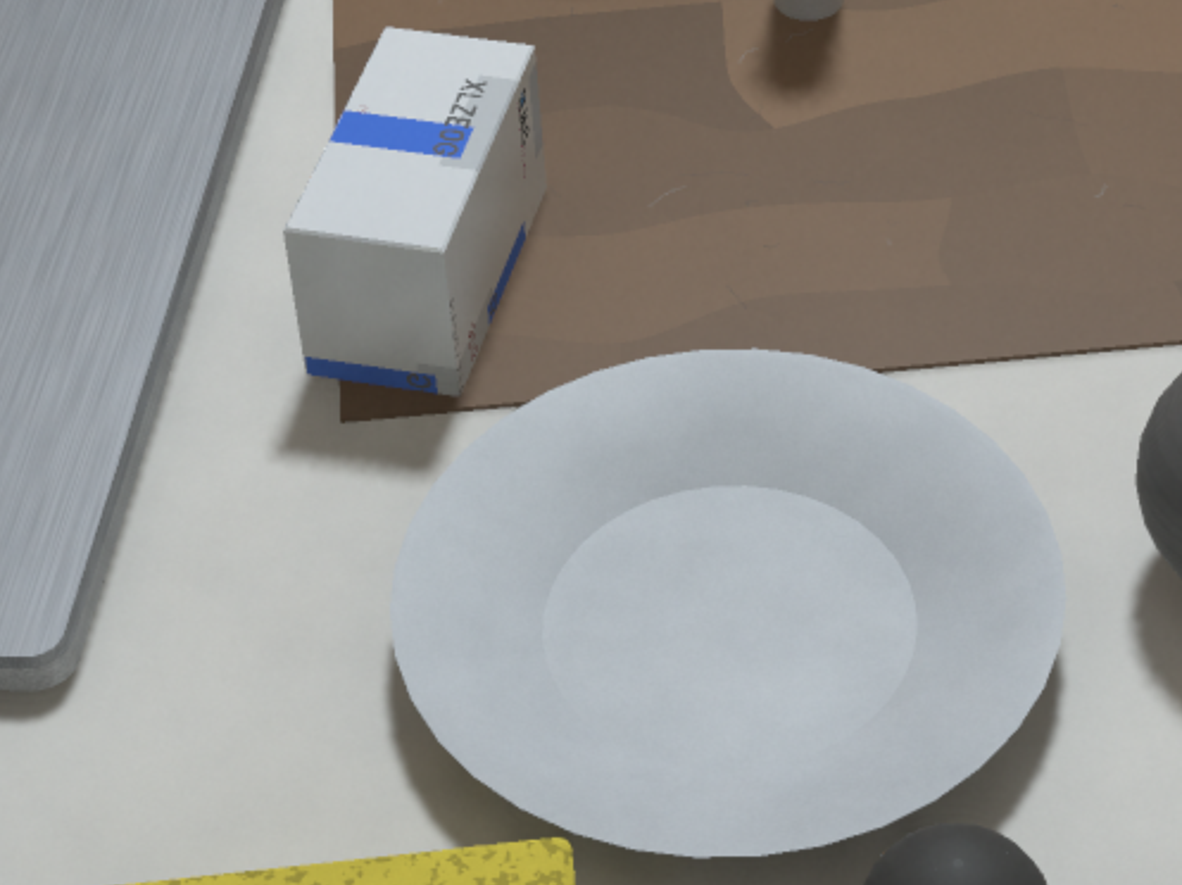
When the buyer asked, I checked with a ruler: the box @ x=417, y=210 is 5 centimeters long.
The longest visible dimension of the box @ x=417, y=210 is 5 centimeters.
